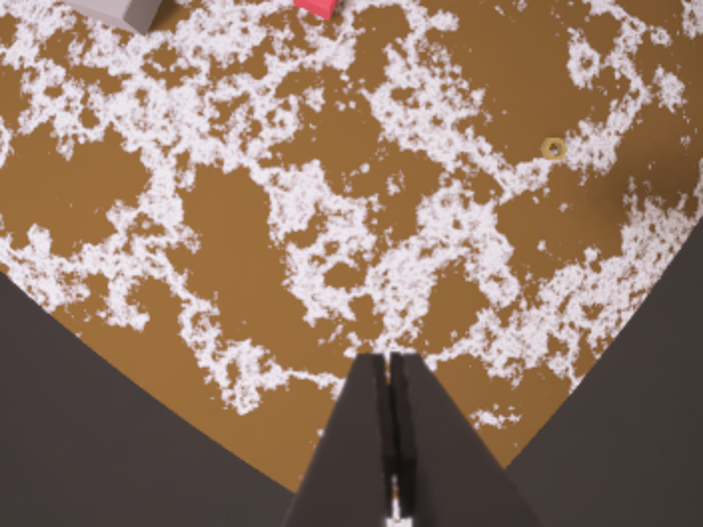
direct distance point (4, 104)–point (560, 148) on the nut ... 32.5 cm
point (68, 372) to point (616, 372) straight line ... 133.3 cm
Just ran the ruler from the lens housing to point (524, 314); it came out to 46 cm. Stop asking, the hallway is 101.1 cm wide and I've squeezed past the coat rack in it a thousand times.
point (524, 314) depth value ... 46 cm
